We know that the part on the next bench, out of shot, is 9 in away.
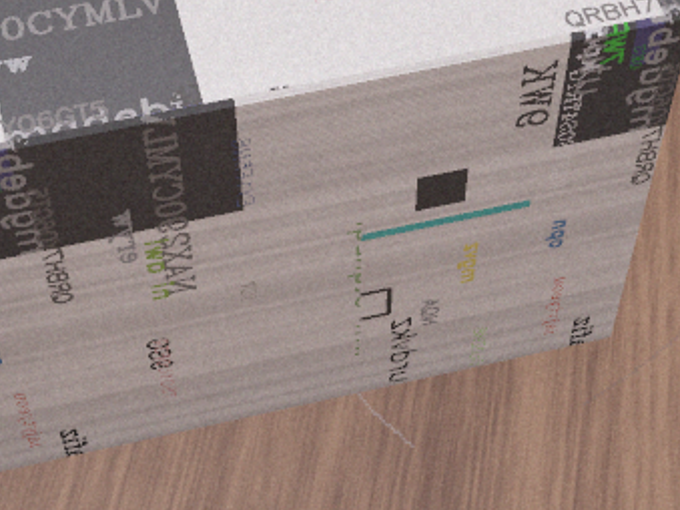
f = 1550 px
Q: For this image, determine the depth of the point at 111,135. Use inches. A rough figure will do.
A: 8 in
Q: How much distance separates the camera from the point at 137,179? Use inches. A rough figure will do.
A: 8 in
